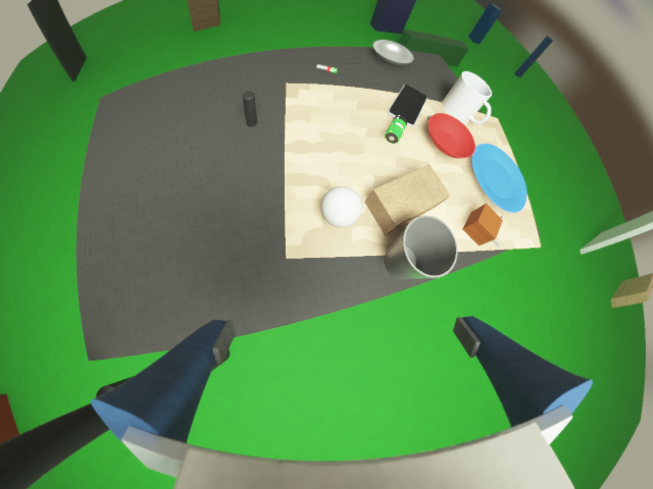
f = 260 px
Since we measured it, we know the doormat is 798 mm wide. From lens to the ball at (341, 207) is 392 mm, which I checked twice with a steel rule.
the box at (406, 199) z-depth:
427 mm
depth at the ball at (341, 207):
392 mm
